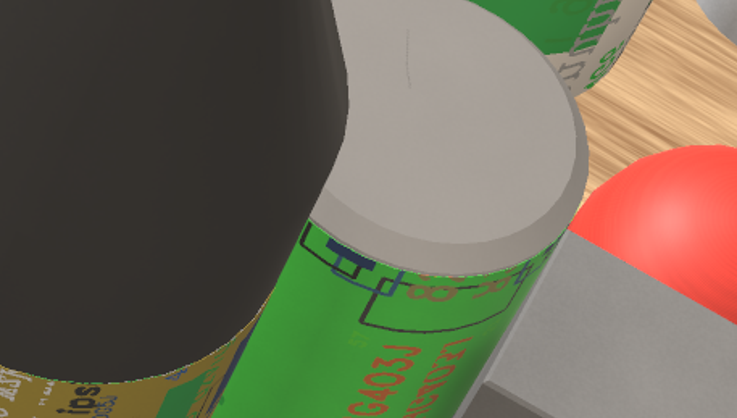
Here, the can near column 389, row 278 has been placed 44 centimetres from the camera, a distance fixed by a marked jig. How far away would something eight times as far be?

It works out to 352 centimetres.

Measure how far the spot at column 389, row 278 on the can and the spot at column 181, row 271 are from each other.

A string stretched from the spot at column 389, row 278 on the can to the spot at column 181, row 271 would measure 7.4 centimetres.

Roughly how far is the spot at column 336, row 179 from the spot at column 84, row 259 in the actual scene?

From the spot at column 336, row 179 to the spot at column 84, row 259 it is 7.9 centimetres.

